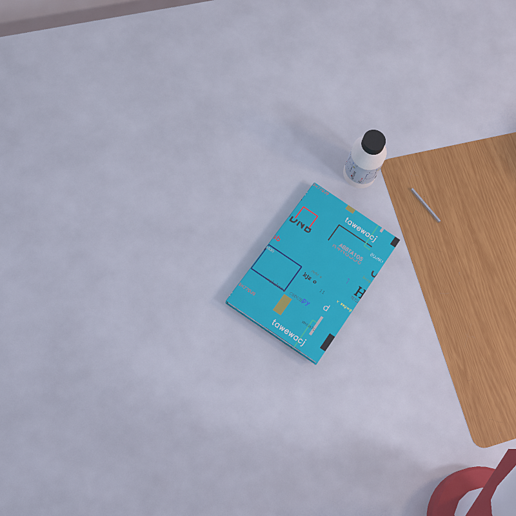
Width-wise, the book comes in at 5.5 in.
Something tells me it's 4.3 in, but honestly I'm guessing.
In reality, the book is 5.5 in wide.
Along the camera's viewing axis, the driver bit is 46.8 in out.
